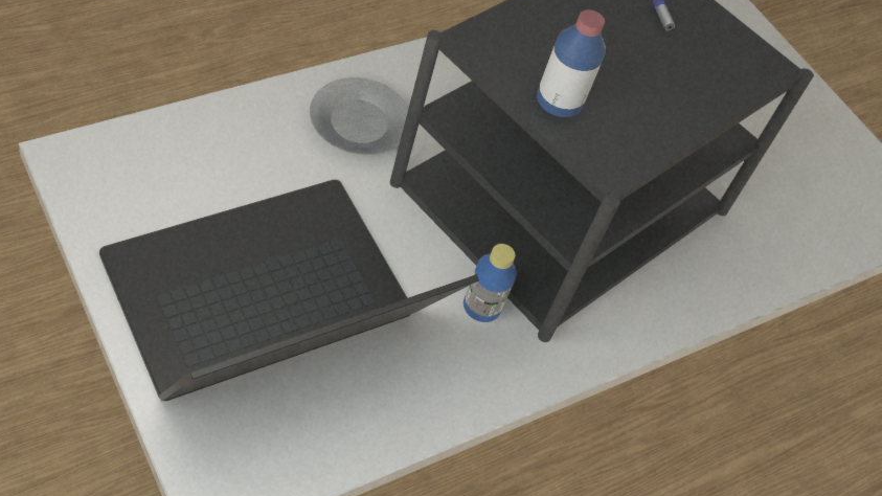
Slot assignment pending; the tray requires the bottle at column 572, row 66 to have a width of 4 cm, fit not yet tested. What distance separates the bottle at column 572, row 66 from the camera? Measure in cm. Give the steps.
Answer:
Actual size ≈ 5.7 cm
Opposite edges: (551, 53), (597, 72)
Size in the image = √((597 - 551)² + (72 - 53)²) = 50 px
Focal length ≈ 1190 px
Distance = focal length · actual size / size in the image = 1190 · 5.7 / 50 = 135.7 cm
